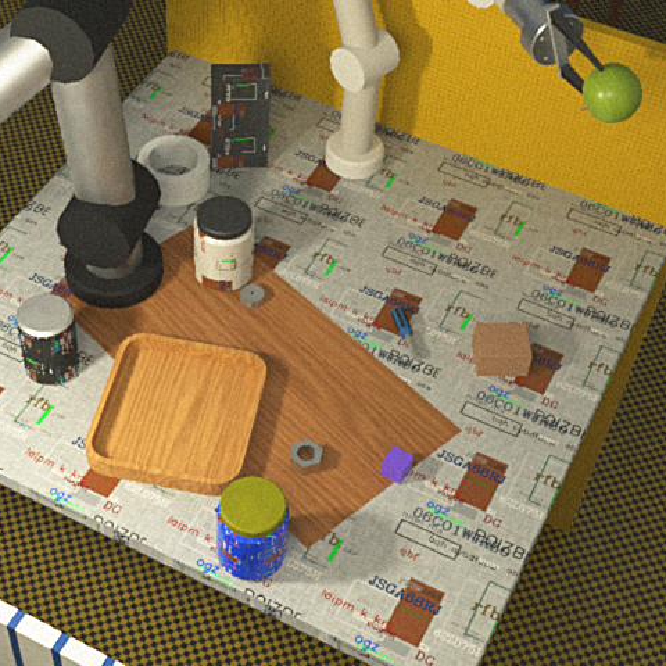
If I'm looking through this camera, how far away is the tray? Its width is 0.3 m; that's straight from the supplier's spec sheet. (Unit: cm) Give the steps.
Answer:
Physical span = 30.0 cm (from the question)
Edge pixels: (101, 398), (253, 428)
Span in pixels = sqrt((253 - 101)^2 + (428 - 398)^2) = 155 px
Focal length ≈ 1320 px
Distance = focal length * physical span / span in pixels = 1320 * 30.0 / 155 = 255.5 cm
